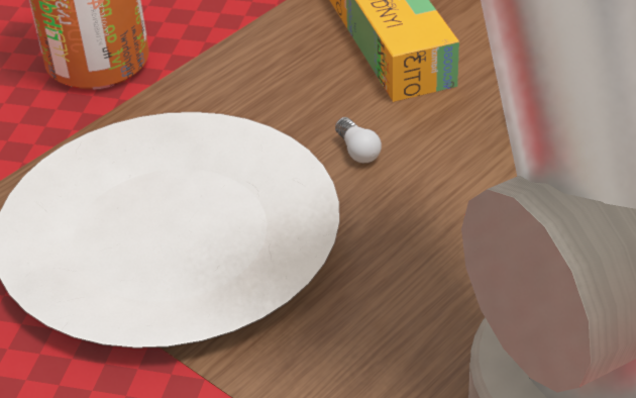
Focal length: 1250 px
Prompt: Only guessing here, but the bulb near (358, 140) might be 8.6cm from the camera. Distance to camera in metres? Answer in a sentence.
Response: I'd say 0.753 metres.

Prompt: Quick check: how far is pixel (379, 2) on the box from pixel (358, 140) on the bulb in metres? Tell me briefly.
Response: Somewhere around 0.125 metres.

